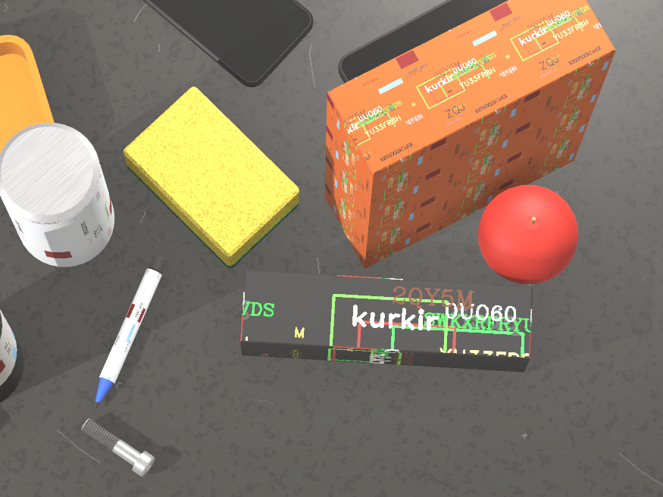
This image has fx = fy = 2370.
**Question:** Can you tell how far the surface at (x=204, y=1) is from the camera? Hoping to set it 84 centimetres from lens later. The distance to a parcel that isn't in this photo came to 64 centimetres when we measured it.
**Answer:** ~164 centimetres.

